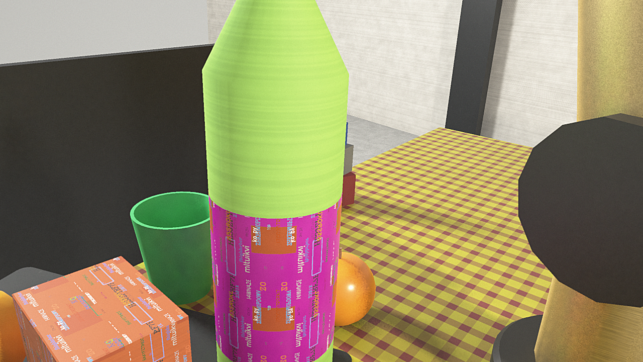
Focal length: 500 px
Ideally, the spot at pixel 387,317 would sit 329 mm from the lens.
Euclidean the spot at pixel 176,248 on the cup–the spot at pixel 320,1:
3744 mm.
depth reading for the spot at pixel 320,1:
3875 mm.
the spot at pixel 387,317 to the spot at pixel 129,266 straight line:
233 mm.
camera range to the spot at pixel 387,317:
457 mm.
